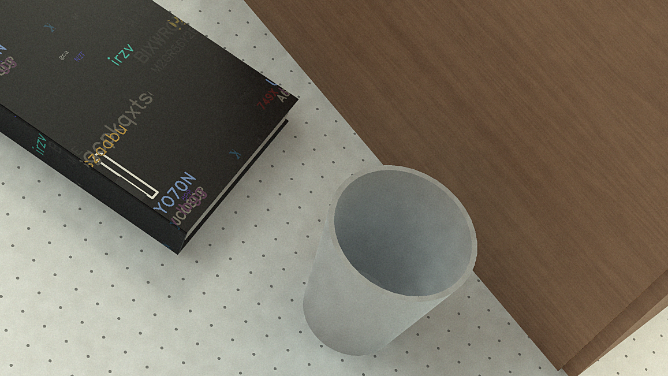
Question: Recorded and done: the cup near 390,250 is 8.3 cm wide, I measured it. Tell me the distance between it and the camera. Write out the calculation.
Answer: True size = 8.3 cm (from the question)
Edge pixels: (332, 198), (424, 314)
Apparent size = √((424 - 332)² + (314 - 198)²) = 148 px
Focal length ≈ 1250 px
Distance = focal length · true size / apparent size = 1250 · 8.3 / 148 = 70.1 cm
